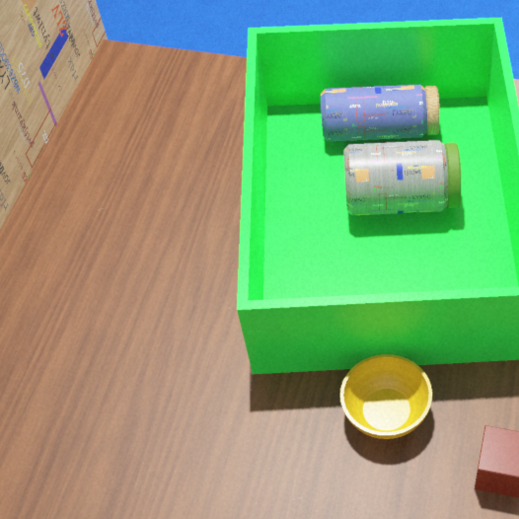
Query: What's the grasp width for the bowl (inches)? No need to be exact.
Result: 3
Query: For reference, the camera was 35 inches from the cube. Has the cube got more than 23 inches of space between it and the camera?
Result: yep
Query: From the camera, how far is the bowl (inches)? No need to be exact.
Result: 38
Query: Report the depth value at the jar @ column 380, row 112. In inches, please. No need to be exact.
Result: 45
